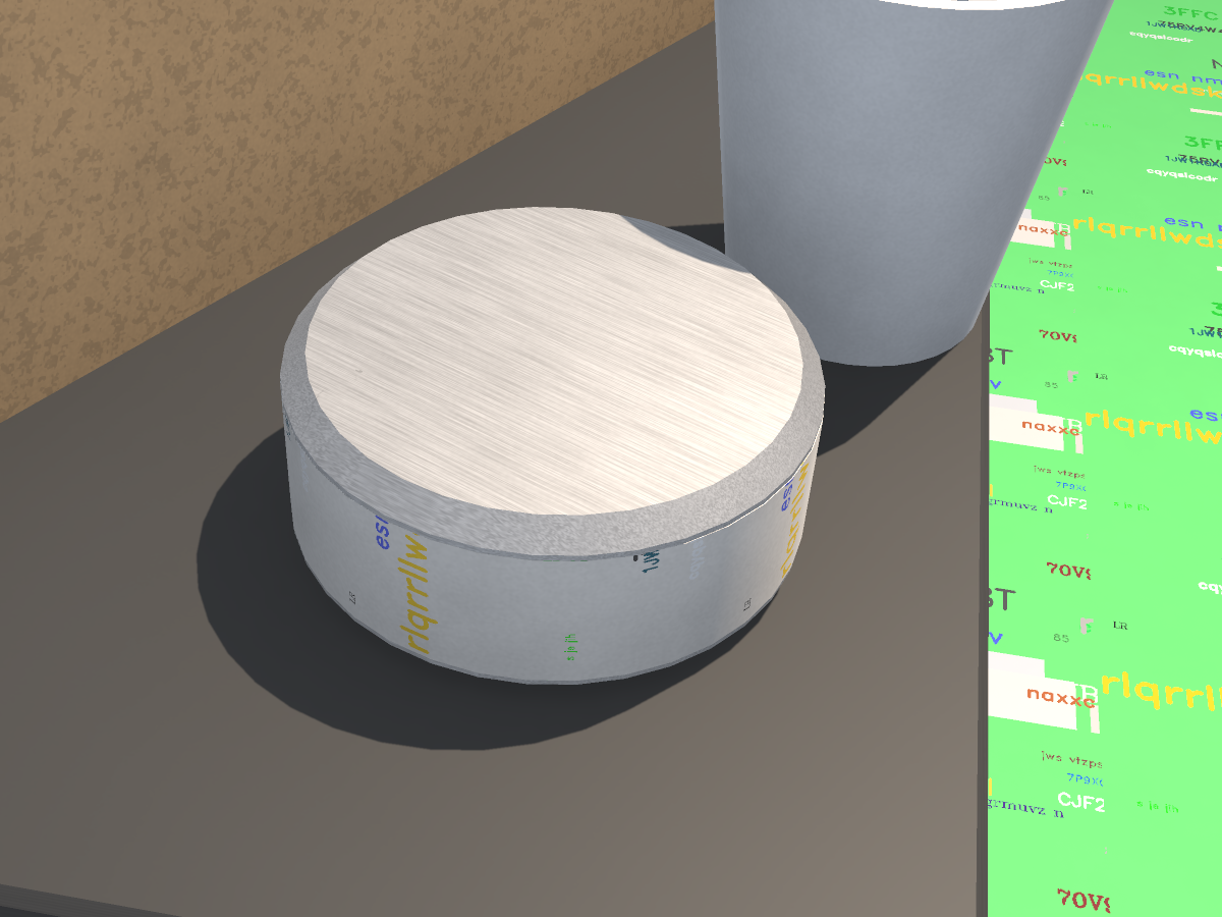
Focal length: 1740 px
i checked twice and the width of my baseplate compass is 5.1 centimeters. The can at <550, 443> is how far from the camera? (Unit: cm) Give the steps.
Actual size ≈ 8.0 cm
Edge pixels: (286, 445), (818, 445)
Size in the image = 818 − 286 = 532 px
Depth = focal length × actual size / size in the image = 1740 × 8.0 / 532 = 26.2 cm
